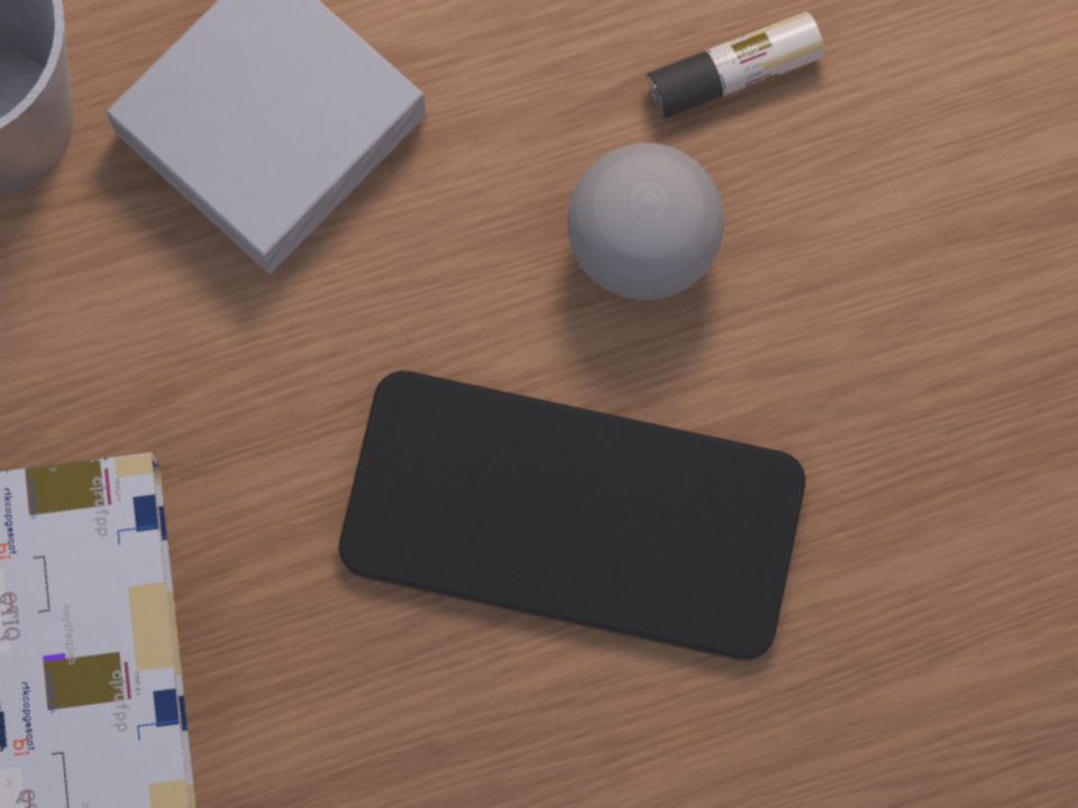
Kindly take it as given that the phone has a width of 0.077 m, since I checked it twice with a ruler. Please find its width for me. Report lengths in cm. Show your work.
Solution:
Physical span ≈ 7.7 cm (given)
So the width is 7.7 cm.
